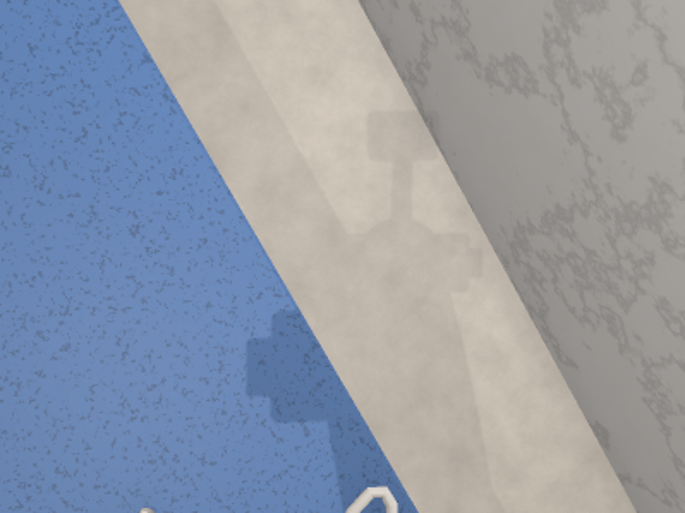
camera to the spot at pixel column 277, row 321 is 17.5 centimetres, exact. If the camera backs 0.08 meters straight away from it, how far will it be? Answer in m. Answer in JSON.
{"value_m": 0.255}

